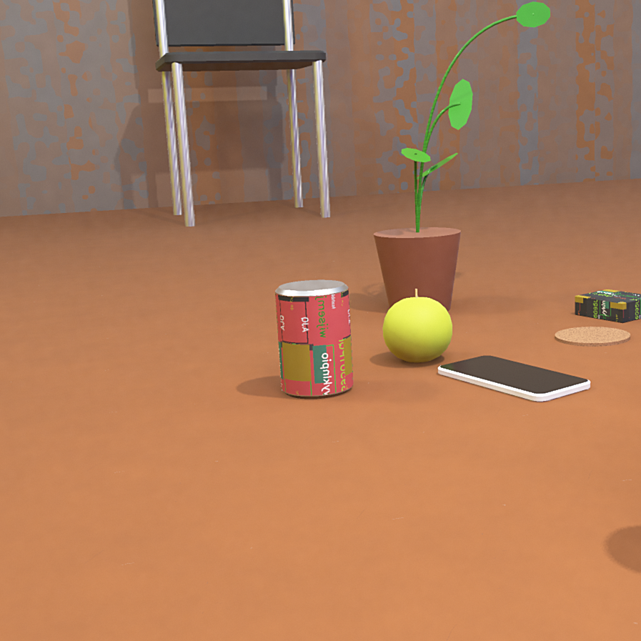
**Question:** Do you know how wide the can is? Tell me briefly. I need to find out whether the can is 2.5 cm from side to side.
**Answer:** Measured across, the can comes to 7.2 cm.

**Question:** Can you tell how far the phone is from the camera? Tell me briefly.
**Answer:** The phone sits 100.7 cm from the camera.

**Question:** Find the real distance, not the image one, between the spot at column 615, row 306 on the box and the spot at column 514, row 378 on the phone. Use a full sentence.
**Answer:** A string stretched from the spot at column 615, row 306 on the box to the spot at column 514, row 378 on the phone would measure 33.3 cm.

